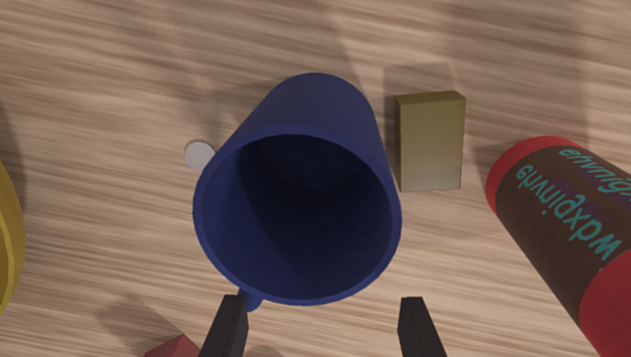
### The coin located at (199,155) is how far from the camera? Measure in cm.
Estimated at 21.1 cm.

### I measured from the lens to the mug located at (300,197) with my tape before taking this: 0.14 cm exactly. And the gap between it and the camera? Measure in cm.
About 20.2 cm, going by the photo. Is 0.14 cm a typo?

